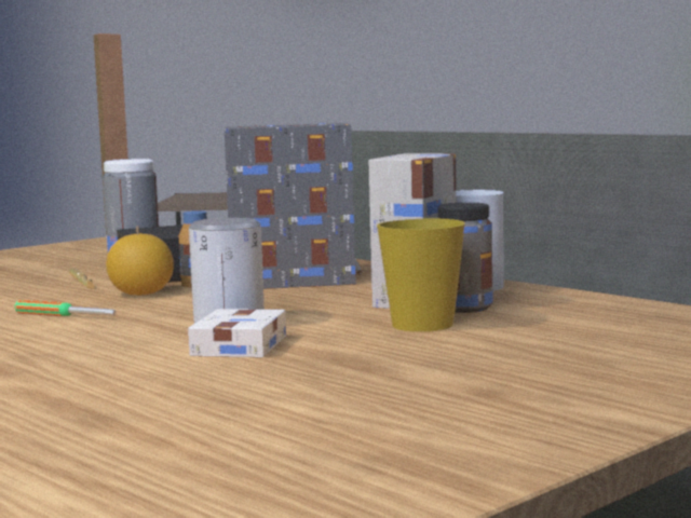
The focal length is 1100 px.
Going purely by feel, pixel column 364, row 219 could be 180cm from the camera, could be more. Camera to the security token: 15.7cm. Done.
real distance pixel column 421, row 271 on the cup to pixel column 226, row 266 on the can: 19.7cm
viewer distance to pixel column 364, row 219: 198.1cm
